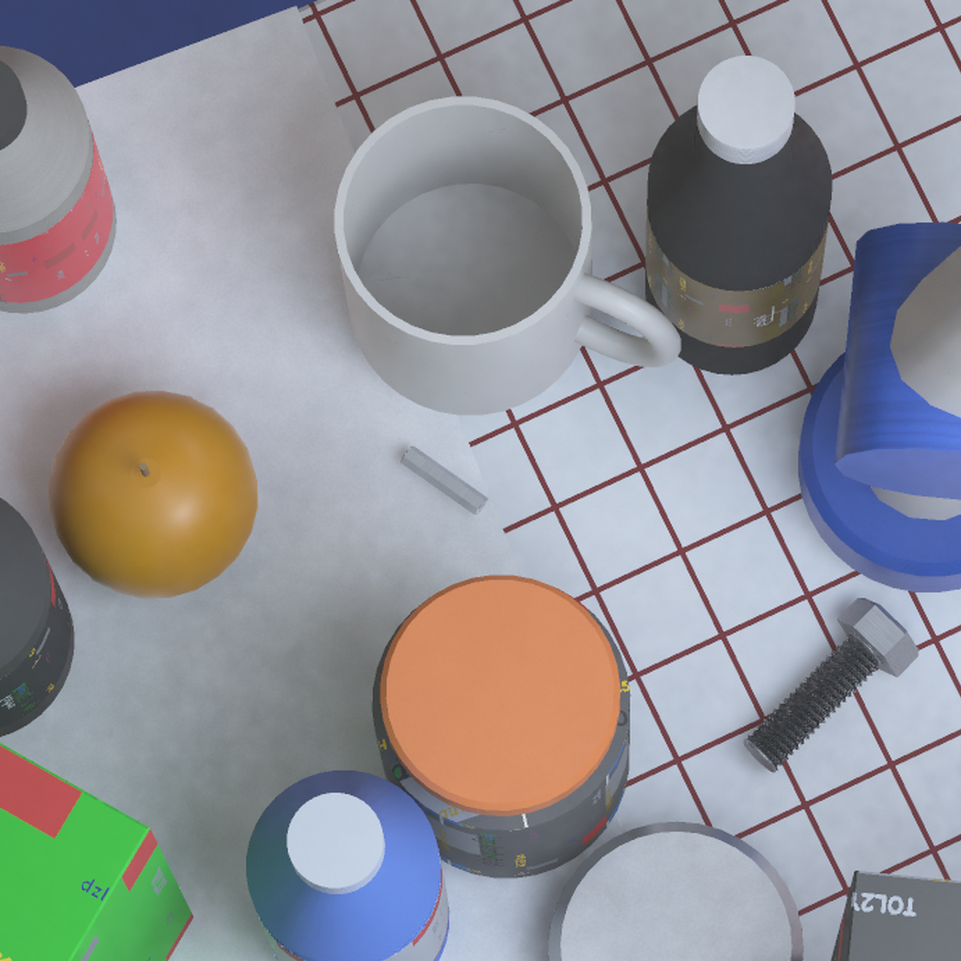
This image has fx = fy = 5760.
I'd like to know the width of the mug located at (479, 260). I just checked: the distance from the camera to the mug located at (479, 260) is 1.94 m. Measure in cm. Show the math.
Depth ≈ 194.0 cm (from the question)
Endpoints: (358, 343), (590, 205)
Apparent size = √((590 − 358)² + (343 − 205)²) = 270 px
Actual size = depth × apparent size / focal length = 194.0 × 270 / 5760 = 9.1 cm
